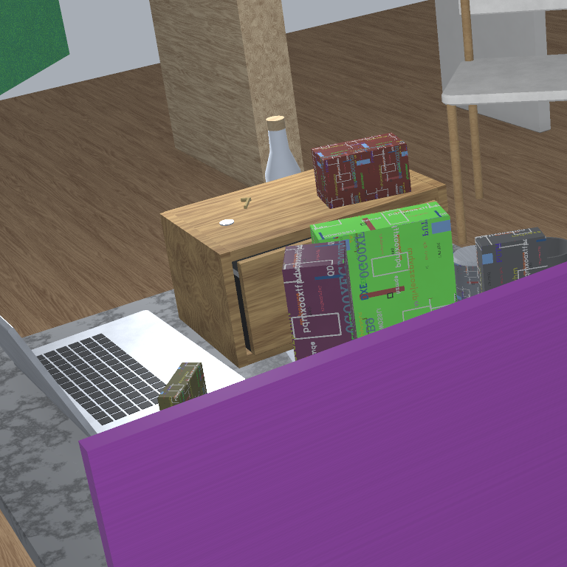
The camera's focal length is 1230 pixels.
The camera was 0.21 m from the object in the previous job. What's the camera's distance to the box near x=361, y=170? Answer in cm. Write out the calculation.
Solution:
Physical size ~ 13.5 cm
Edge pixels: (315, 179), (407, 161)
Apparent size = sqrt((407 - 315)**2 + (179 - 161)**2) = 94 px
Depth = focal length * physical size / apparent size = 1230 * 13.5 / 94 = 176.6 cm
